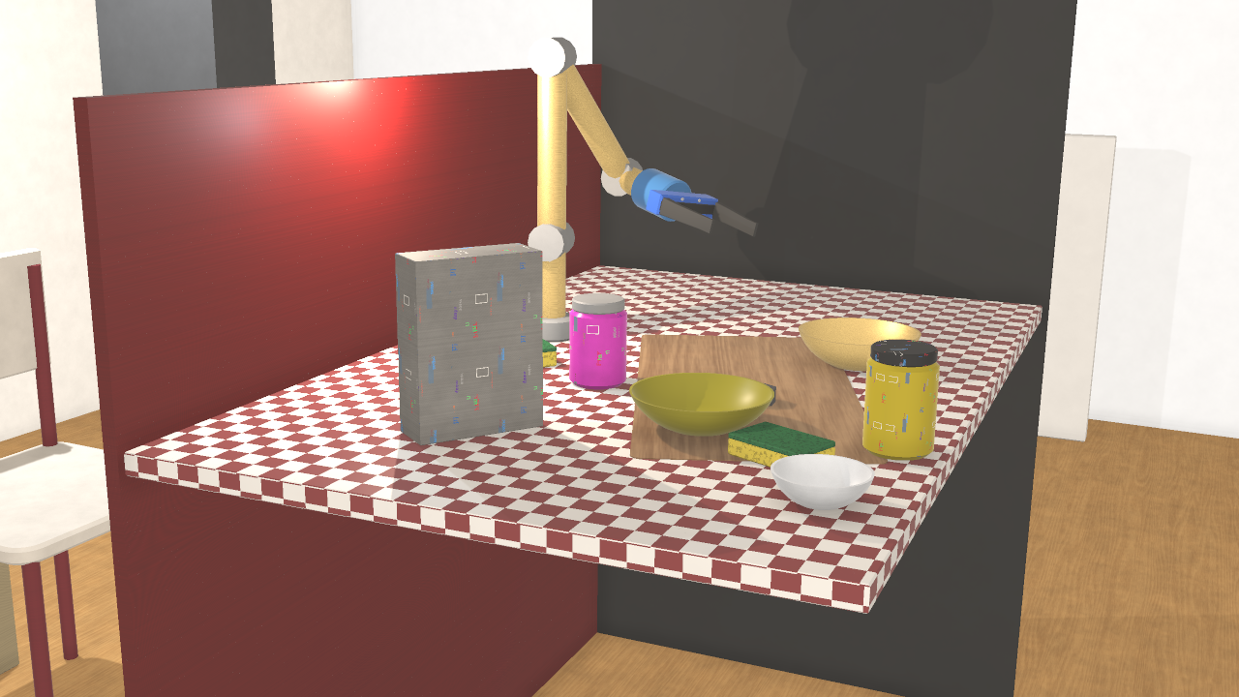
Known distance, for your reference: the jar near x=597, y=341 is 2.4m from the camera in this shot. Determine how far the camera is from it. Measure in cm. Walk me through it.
Depth = 240.0 cm (from the question)
There's nothing to calculate: the depth is 240.0 cm.
